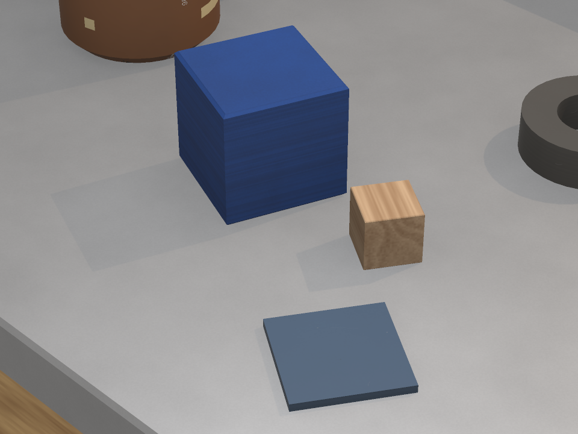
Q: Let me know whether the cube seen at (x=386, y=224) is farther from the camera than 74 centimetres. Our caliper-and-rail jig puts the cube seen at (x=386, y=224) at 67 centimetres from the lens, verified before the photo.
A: no
